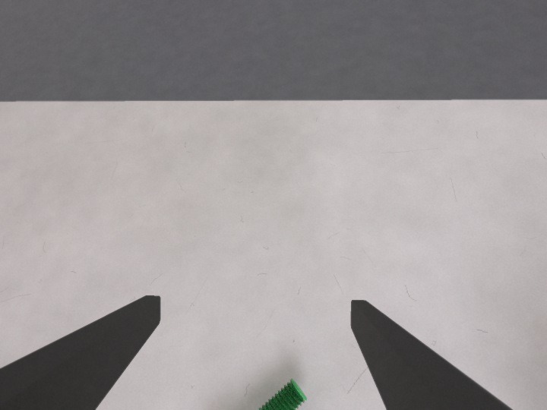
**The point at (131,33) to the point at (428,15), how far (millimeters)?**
roughly 1388 mm

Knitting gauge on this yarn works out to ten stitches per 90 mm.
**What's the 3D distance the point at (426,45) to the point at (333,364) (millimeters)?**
roughly 1391 mm

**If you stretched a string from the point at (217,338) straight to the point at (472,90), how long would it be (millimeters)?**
roughly 1241 mm

